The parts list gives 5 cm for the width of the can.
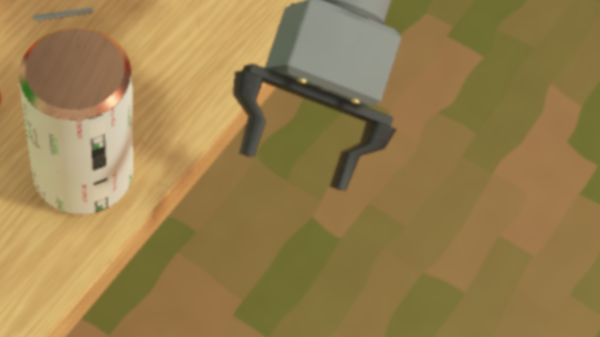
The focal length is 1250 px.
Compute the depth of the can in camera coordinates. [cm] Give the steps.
True size ~ 5.0 cm (your figure)
Edges: (25, 122), (131, 119)
Size in the image = sqrt((131 - 25)**2 + (122 - 119)**2) = 106 px
Depth = focal length * true size / size in the image = 1250 * 5.0 / 106 = 59.0 cm
